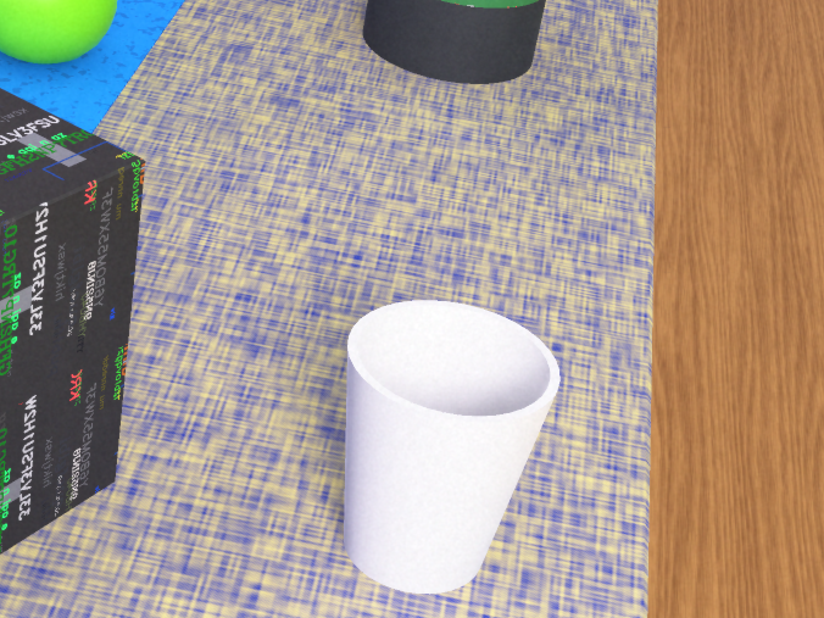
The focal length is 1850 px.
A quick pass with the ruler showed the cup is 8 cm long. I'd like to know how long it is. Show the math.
Physical size = 8.0 cm (your figure)
No estimate is needed, so the answer is 8.0 cm.
